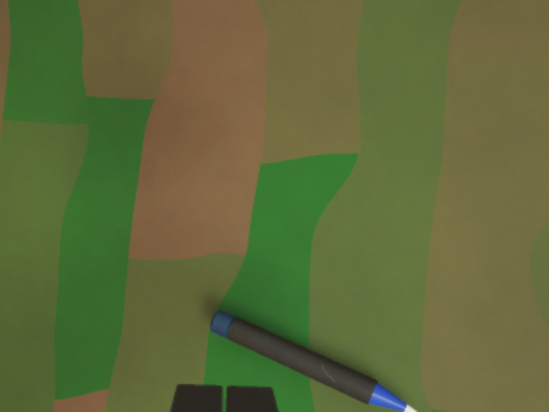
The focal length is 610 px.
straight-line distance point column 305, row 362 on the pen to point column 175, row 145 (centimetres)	11
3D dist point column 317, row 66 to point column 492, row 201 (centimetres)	8.9
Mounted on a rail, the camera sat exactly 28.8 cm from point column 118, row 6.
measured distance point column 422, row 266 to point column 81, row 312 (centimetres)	15
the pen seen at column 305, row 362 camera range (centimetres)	23.3
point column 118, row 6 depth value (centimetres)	28.8
